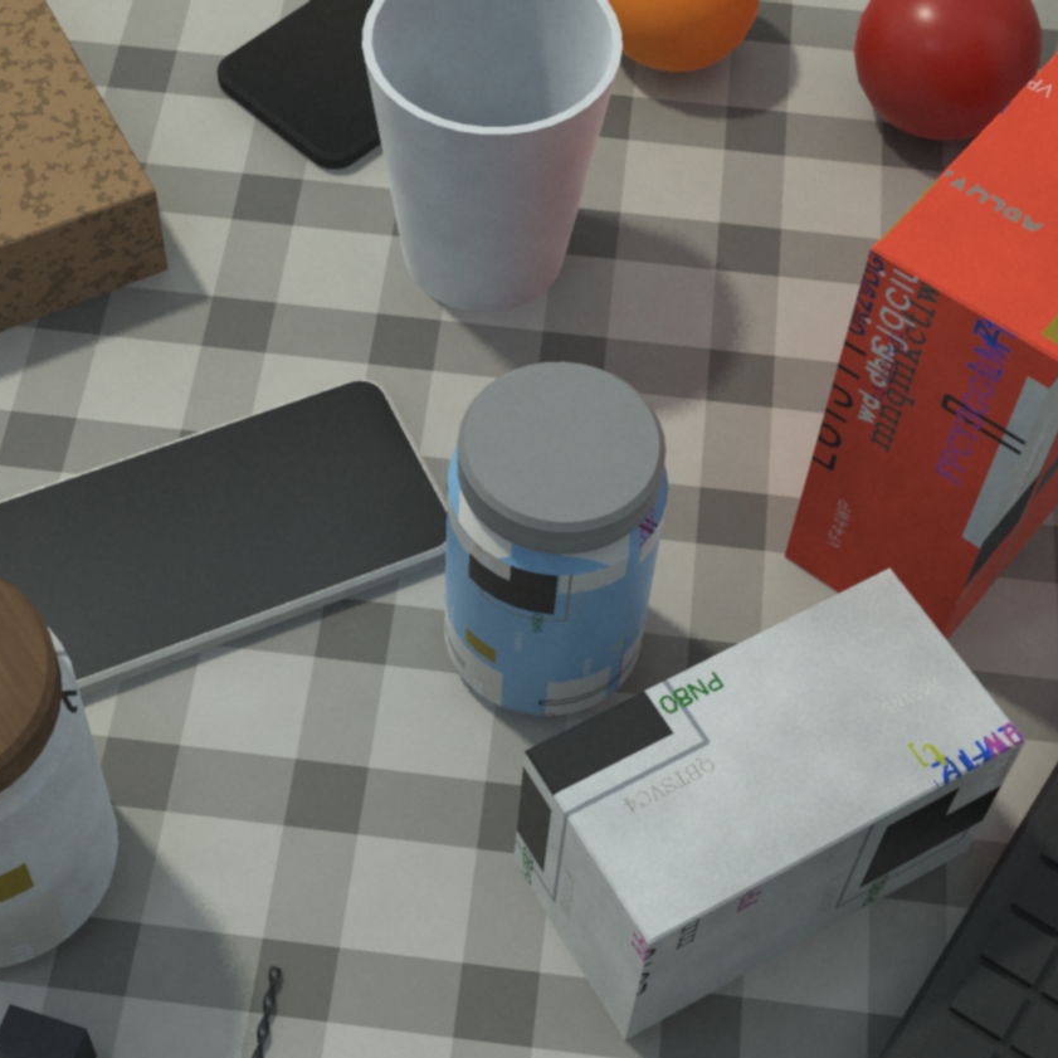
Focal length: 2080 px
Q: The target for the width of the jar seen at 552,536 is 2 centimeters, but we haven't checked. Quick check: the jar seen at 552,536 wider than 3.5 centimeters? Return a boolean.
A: True
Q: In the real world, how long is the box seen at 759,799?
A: 13.8 centimeters.
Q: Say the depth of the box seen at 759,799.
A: 55.2 centimeters.
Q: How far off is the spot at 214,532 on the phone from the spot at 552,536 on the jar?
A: 15.4 centimeters.
